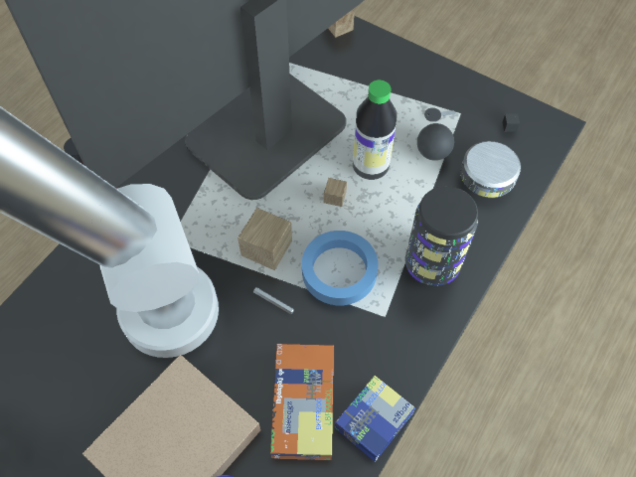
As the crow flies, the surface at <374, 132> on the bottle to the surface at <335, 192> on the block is 11 cm.
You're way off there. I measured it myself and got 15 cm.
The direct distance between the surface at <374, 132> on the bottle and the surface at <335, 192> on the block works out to 15 cm.
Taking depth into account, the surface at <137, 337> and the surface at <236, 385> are 19 cm apart.
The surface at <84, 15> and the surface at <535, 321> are 194 cm apart.
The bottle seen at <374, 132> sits 135 cm from the camera.
